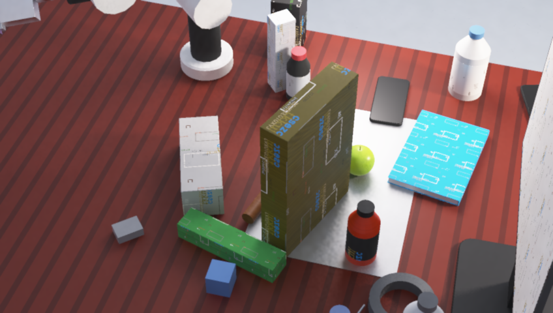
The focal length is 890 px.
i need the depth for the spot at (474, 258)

About 1.56 m

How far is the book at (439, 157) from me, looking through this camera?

About 1.73 m

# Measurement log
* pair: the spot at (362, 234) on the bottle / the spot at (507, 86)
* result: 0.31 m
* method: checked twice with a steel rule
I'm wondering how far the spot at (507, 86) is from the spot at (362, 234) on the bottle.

0.31 m

